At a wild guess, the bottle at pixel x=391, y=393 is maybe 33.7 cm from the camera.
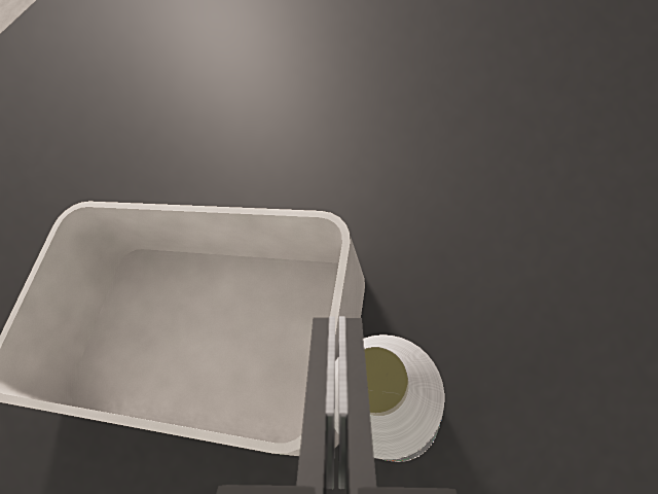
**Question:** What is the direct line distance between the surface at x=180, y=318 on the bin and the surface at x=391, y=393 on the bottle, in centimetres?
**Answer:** 25.9 cm

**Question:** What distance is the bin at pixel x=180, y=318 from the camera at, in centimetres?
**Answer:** 40.2 cm

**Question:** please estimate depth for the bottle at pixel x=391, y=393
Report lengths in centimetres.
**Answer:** 20.1 cm

